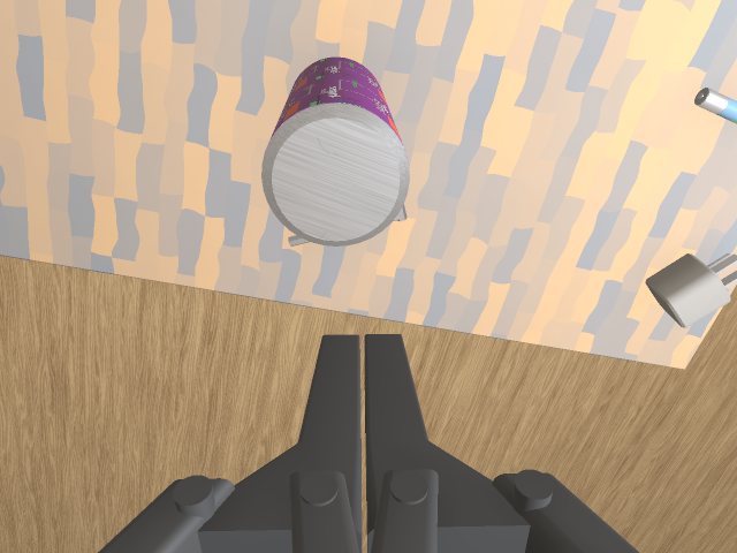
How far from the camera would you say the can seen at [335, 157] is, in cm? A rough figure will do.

19 cm

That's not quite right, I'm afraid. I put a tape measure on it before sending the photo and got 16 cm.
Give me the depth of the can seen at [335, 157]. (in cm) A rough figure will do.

16 cm

